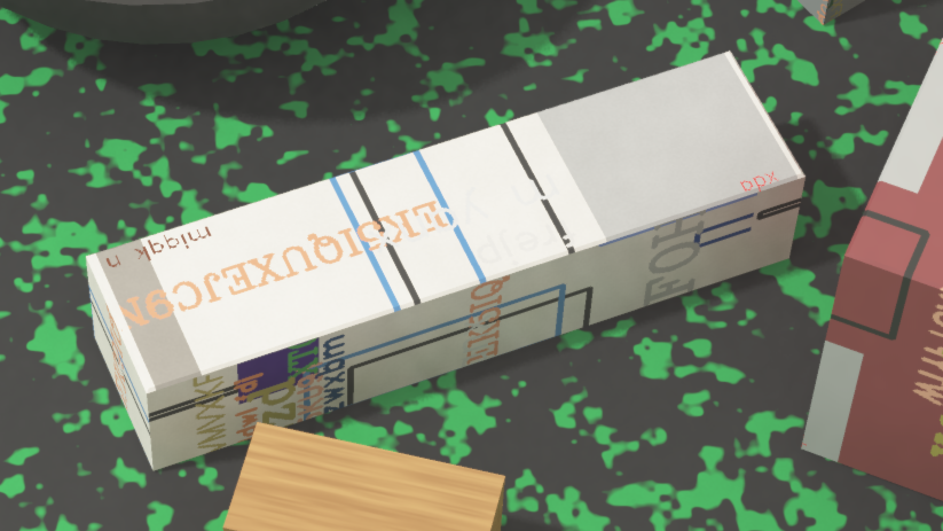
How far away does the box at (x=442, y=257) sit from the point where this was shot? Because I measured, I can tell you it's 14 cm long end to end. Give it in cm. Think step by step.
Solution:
Physical span = 14.0 cm (as stated)
Endpoints: (108, 367), (784, 141)
Apparent span = √((784 - 108)² + (367 - 141)²) = 713 px
Focal length ≈ 3280 px
Depth = focal length · physical span / apparent span = 3280 · 14.0 / 713 = 64.4 cm
